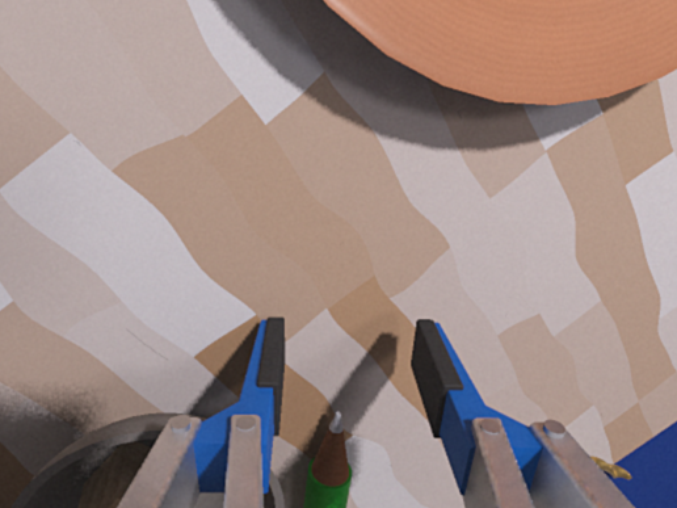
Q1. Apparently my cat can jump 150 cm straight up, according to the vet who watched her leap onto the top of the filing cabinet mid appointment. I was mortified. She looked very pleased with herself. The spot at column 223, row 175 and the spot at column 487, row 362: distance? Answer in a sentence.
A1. The distance from the spot at column 223, row 175 to the spot at column 487, row 362 is 13.2 cm.

